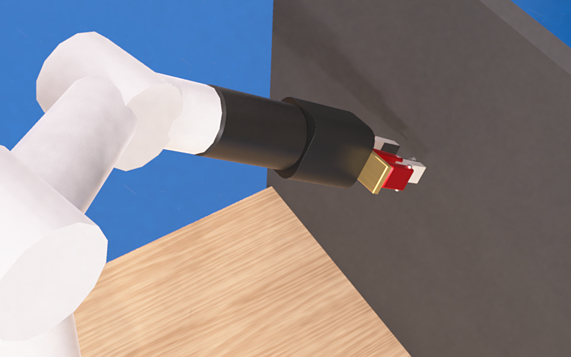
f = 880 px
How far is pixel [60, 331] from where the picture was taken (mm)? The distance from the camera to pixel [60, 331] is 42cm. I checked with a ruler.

420 millimeters

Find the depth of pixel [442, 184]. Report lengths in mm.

762 millimeters

